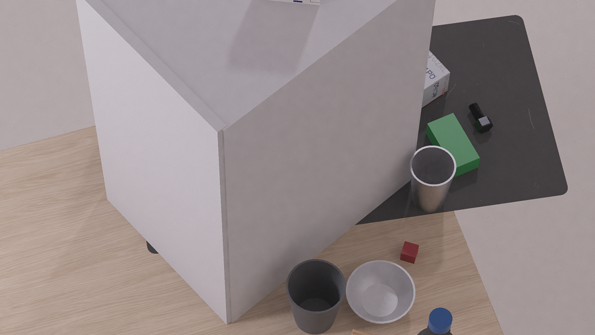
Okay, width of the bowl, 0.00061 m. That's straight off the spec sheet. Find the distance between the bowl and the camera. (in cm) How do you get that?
0.00061 m can't be right, so I'll go by the picture.
Real span ≈ 10.7 cm
Opposite edges: (346, 291), (415, 291)
Apparent span = 415 - 346 = 69 px
Focal length ≈ 1940 px
Distance = focal length · real span / apparent span = 1940 · 10.7 / 69 = 300.8 cm
